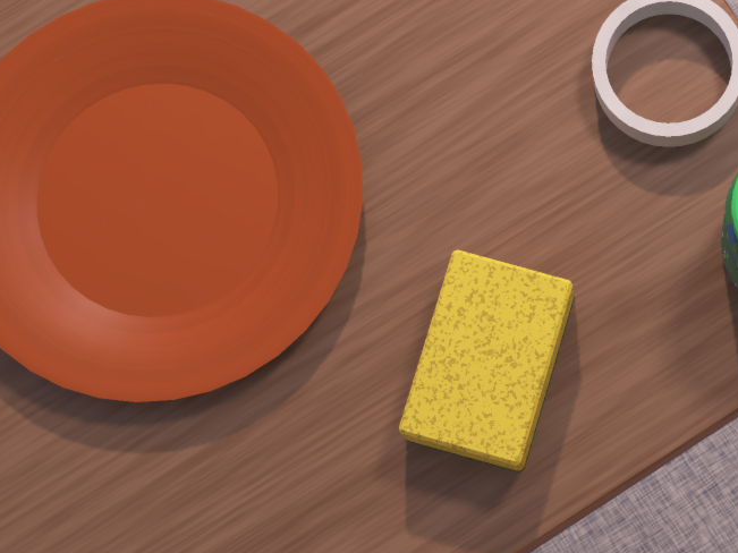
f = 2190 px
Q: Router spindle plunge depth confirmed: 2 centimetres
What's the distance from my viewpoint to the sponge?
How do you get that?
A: Physical size ≈ 7.5 cm
Opposite edges: (425, 342), (550, 379)
Size in pixels = √((550 - 425)² + (379 - 342)²) = 130 px
Depth = focal length × physical size / size in pixels = 2190 × 7.5 / 130 = 126.3 cm
